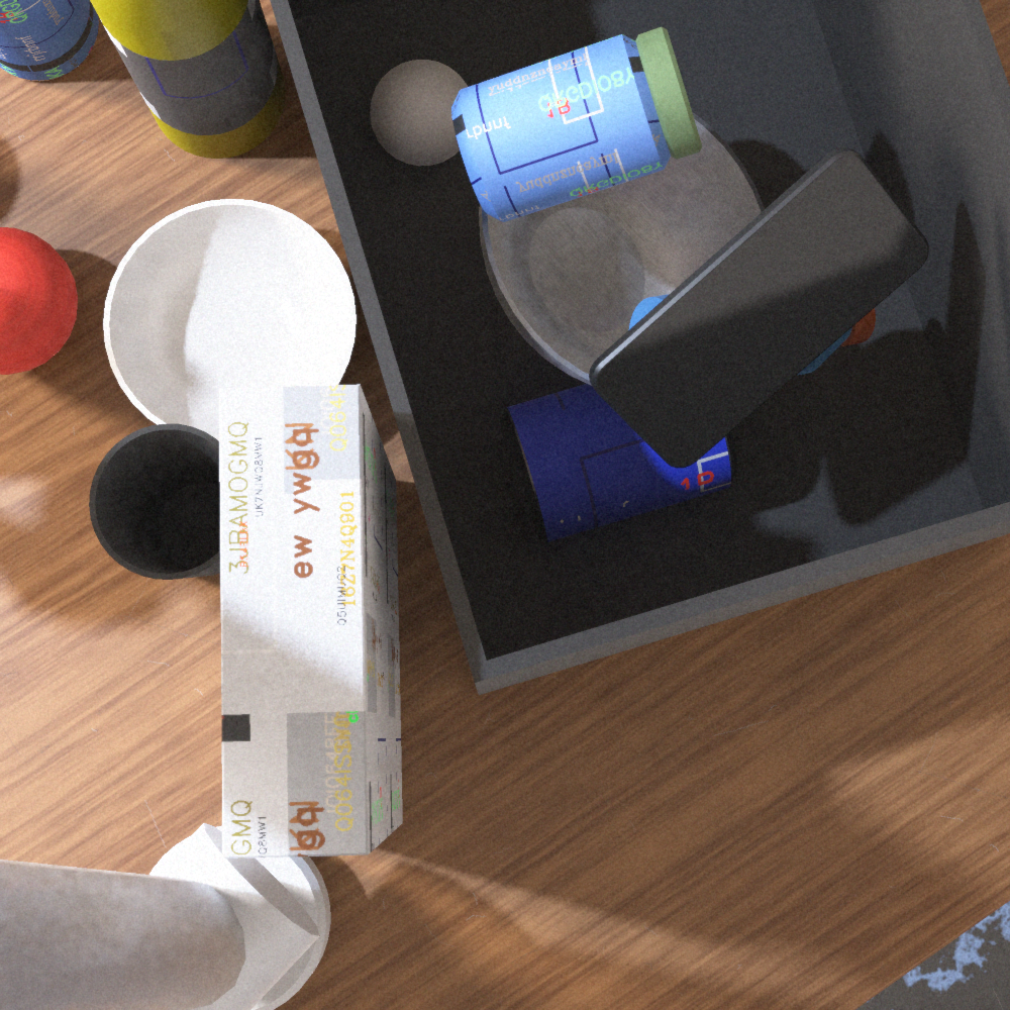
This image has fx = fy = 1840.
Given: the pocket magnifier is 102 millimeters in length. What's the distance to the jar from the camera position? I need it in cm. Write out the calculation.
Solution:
Real size ≈ 10.3 cm
Endpoints: (464, 160), (684, 88)
Size in the image = √((684 - 464)² + (160 - 88)²) = 231 px
Distance from the camera = focal length × real size / size in the image = 1840 × 10.3 / 231 = 82.0 cm
